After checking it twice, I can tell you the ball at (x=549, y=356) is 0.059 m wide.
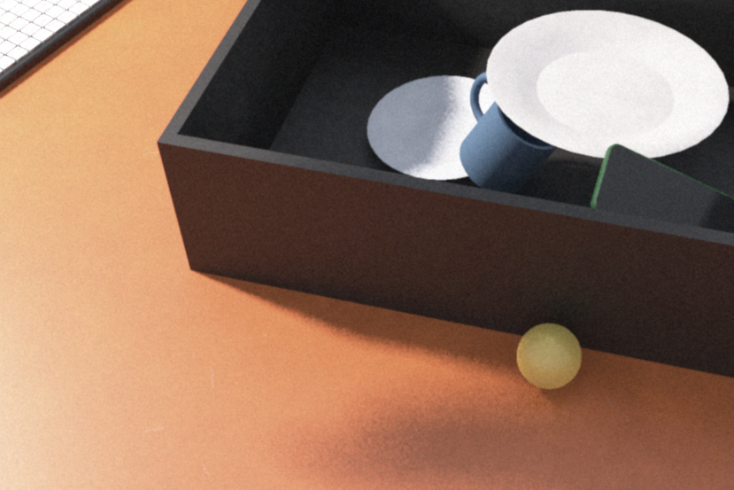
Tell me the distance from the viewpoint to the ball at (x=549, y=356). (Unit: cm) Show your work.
True span = 5.9 cm (from the question)
Opposite edges: (526, 333), (571, 378)
Span in the image = √((571 − 526)² + (378 − 333)²) = 64 px
Focal length ≈ 1330 px
Depth = focal length × true span / span in the image = 1330 × 5.9 / 64 = 122.6 cm
